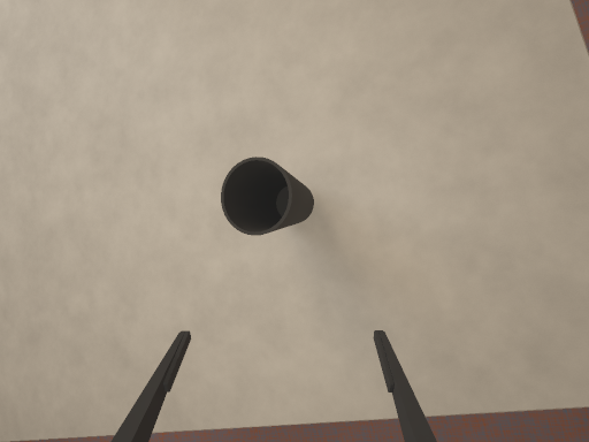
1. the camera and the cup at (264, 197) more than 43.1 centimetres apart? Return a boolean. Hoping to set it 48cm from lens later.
False
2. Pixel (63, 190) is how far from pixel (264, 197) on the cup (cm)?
~36.7 centimetres.
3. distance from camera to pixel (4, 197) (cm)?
~57.1 centimetres.
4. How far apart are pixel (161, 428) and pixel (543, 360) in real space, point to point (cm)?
~47.2 centimetres.
